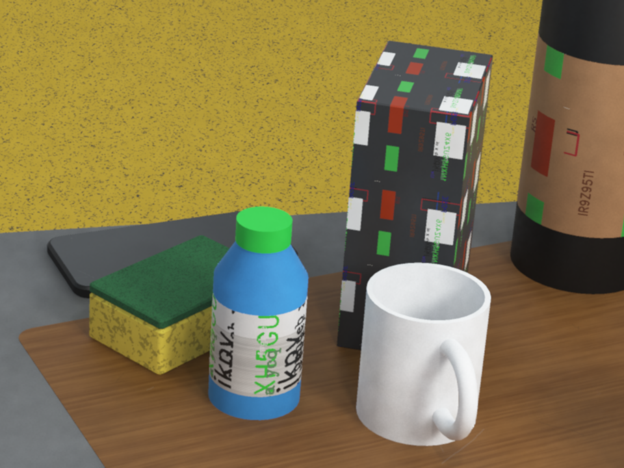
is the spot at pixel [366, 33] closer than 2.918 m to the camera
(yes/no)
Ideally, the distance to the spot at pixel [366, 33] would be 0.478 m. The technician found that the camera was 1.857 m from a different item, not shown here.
no

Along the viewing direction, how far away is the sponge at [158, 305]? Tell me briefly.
1.068 m or so.

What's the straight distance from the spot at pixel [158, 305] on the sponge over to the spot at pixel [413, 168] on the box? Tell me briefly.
Roughly 0.163 m.

